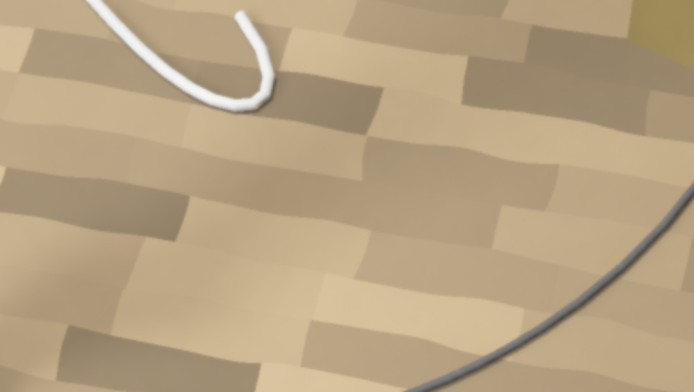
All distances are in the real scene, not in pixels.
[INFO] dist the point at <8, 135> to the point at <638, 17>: 34 centimeters
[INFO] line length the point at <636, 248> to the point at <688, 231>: 3 centimeters
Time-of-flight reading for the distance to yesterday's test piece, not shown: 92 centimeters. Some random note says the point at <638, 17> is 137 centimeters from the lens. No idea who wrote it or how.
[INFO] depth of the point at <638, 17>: 131 centimeters
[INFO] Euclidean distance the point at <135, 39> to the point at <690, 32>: 29 centimeters
